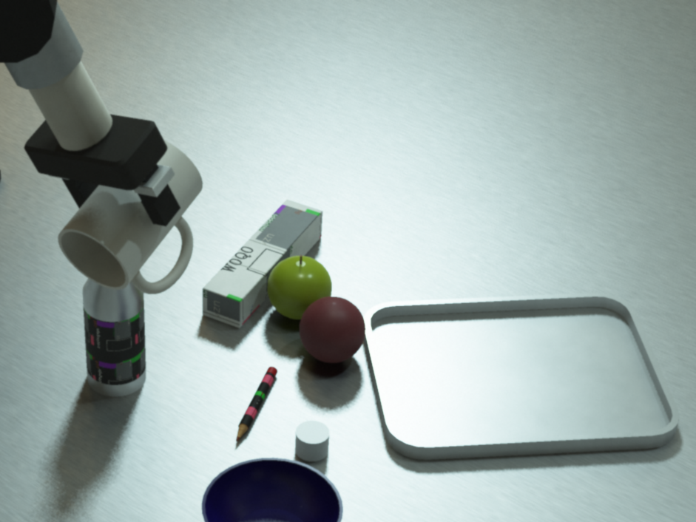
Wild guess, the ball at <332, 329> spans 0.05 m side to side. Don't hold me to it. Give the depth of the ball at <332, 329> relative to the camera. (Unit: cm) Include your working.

True size: about 6.5 cm
Opposite edges: (299, 329), (365, 329)
Apparent size = 365 - 299 = 66 px
Focal length: about 1710 px
Distance = focal length * true size / apparent size = 1710 * 6.5 / 66 = 168.4 cm
